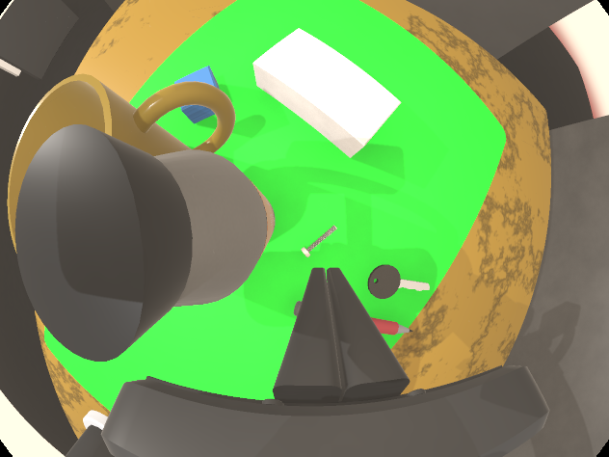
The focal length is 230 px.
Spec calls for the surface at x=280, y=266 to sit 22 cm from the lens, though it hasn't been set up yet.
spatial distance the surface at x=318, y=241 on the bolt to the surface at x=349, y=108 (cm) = 9.2
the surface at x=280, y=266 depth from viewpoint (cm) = 16.5
